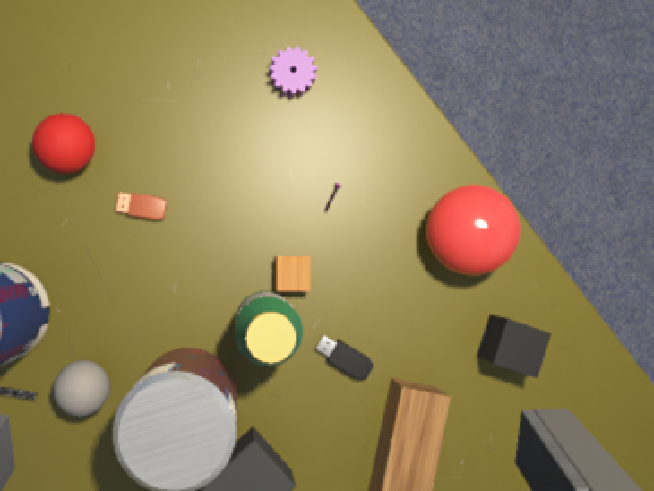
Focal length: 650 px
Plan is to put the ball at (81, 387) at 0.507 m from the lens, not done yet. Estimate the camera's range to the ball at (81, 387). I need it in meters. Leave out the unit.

0.447

